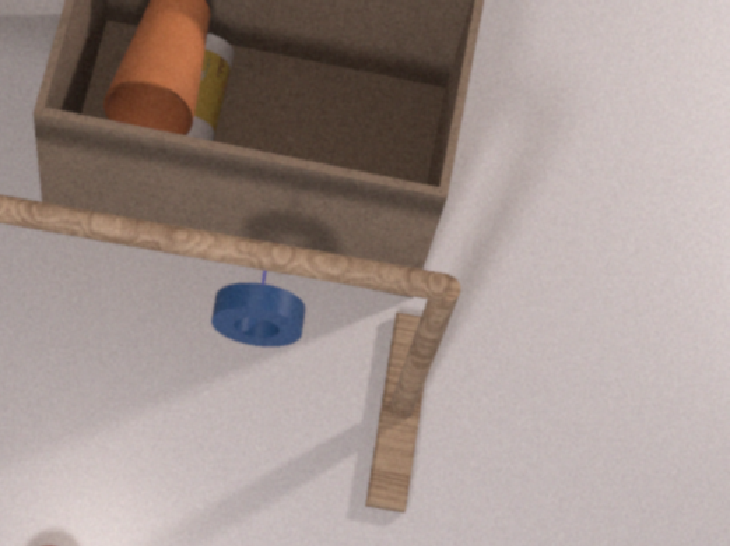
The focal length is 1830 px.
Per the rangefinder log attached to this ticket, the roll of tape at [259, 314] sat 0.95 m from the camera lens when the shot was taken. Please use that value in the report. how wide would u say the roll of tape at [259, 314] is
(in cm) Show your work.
Depth = 95.0 cm, as given
Opposite edges: (214, 307), (303, 322)
Size in pixels = sqrt((303 - 214)^2 + (322 - 307)^2) = 90 px
Actual size = depth * size in pixels / focal length = 95.0 * 90 / 1830 = 4.7 cm
